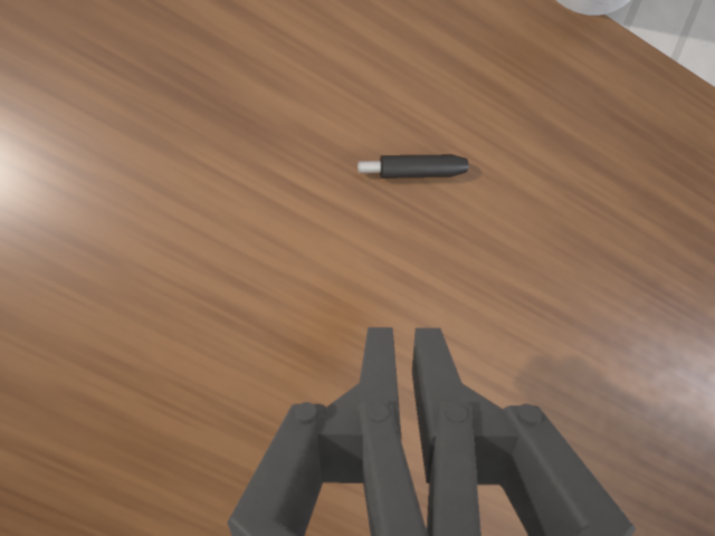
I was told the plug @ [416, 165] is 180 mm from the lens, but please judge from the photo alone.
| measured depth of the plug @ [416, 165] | 177 mm. |
